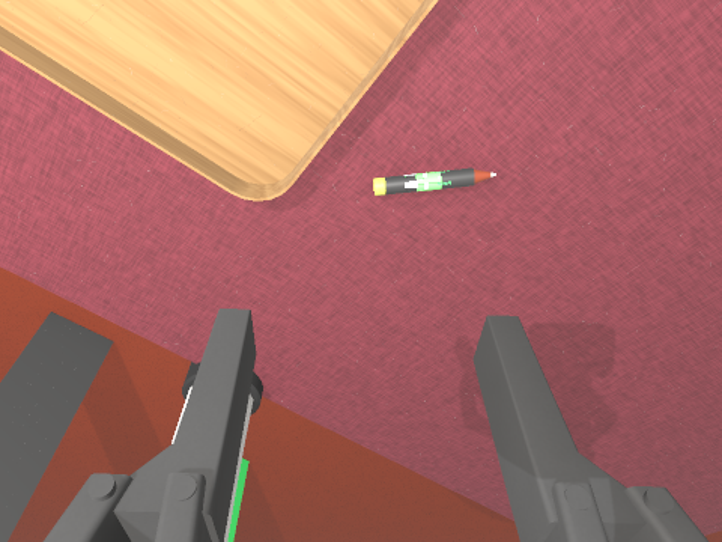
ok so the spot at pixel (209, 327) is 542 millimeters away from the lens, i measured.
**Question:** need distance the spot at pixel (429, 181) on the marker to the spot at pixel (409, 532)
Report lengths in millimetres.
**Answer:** 2302 millimeters.

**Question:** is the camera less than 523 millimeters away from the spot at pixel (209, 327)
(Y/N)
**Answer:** N.

